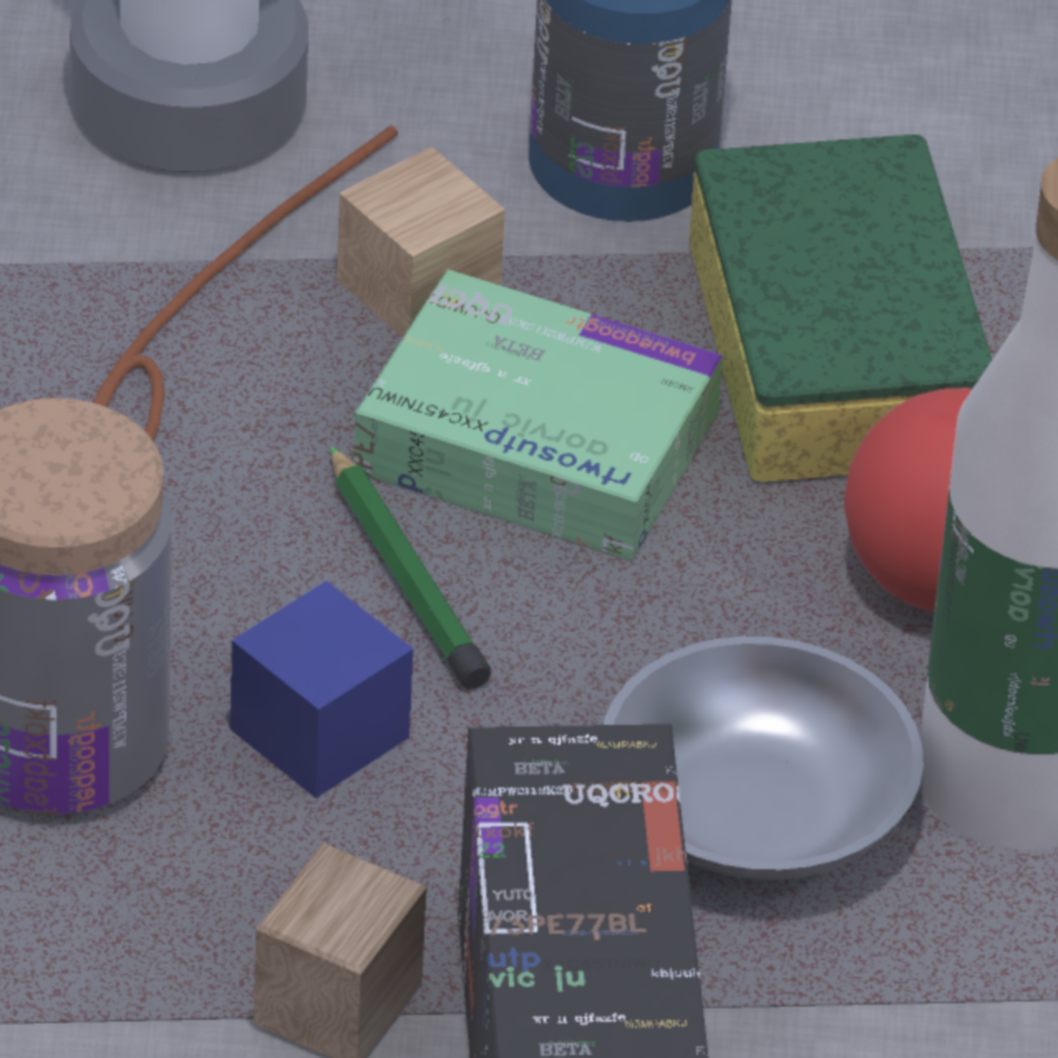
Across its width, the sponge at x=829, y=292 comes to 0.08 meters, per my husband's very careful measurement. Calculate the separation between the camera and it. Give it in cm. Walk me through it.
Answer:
Real size = 8.0 cm (from the question)
Endpoints: (711, 329), (961, 263)
Size in pixels = √((961 - 711)² + (329 - 263)²) = 259 px
Focal length ≈ 7310 px
Depth = focal length · real size / size in pixels = 7310 · 8.0 / 259 = 225.8 cm
